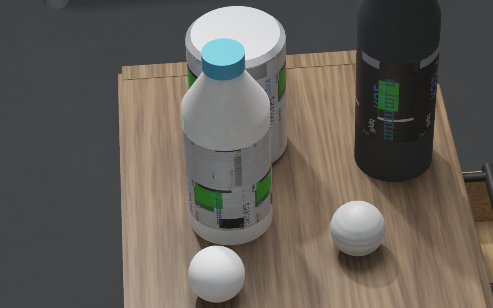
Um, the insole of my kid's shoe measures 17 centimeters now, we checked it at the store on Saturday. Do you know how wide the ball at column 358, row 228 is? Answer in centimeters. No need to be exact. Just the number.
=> 4
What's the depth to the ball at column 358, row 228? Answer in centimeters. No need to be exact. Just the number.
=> 116
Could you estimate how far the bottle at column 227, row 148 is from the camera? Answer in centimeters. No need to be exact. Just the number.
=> 113
